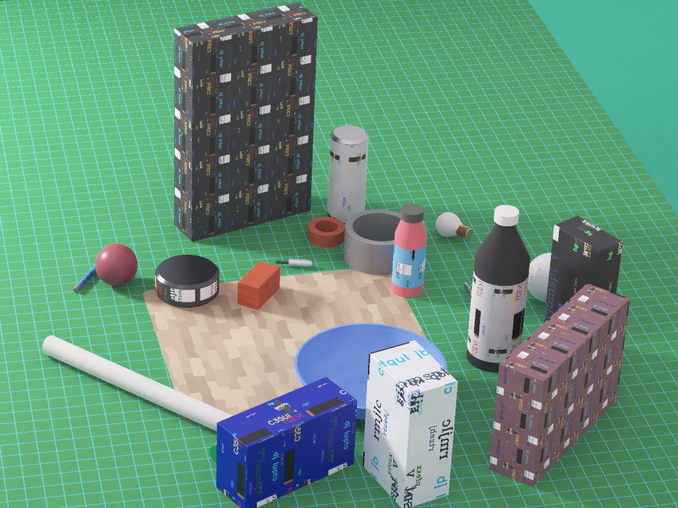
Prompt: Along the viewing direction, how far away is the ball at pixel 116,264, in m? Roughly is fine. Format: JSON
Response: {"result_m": 2.8}

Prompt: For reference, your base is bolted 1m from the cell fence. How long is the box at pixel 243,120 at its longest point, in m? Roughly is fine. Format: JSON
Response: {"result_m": 0.3}

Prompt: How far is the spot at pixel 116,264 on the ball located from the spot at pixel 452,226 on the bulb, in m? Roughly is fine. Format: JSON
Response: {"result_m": 0.5}

